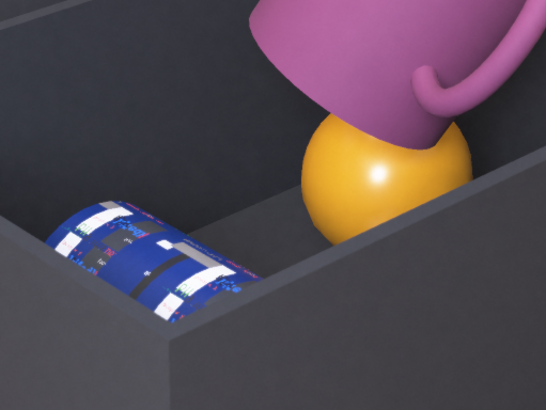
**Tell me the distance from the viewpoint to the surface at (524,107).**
about 734 mm

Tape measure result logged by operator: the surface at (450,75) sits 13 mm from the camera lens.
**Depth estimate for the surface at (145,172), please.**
about 698 mm

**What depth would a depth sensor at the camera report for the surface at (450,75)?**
That 13 mm doesn't fit this picture. I'd estimate 620 mm.

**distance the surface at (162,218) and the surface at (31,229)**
about 68 mm

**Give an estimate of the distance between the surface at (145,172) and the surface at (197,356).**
about 250 mm

